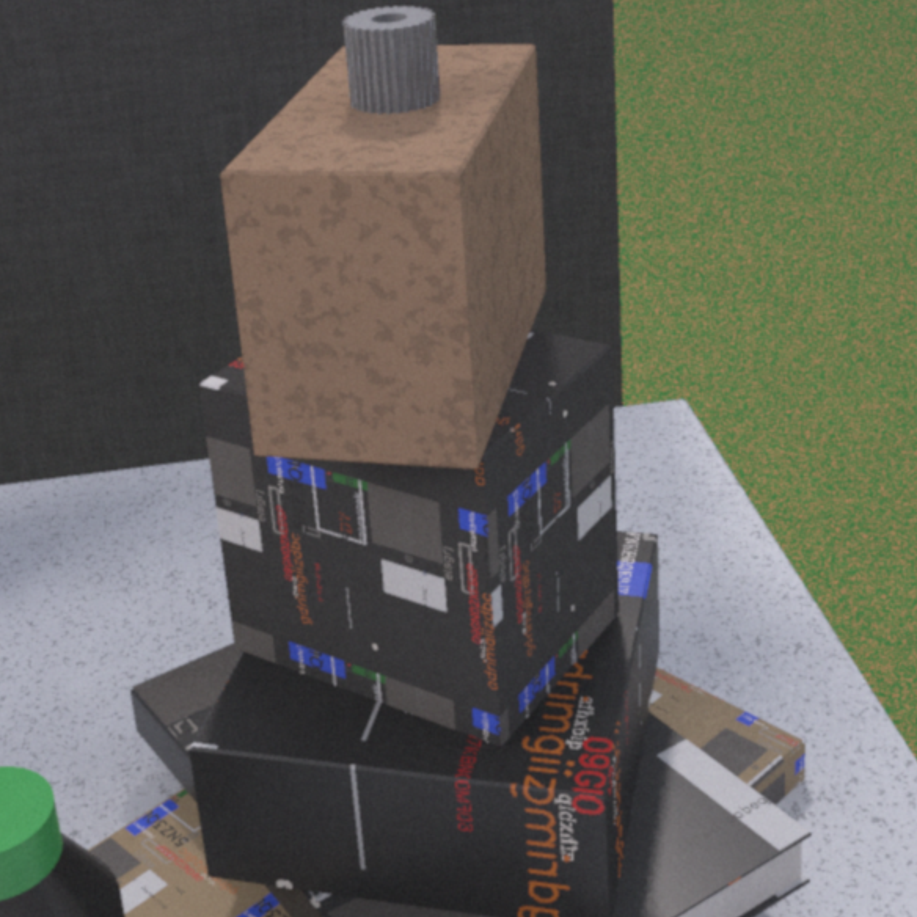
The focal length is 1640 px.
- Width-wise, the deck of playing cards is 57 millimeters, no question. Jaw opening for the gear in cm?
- 2.2 centimeters
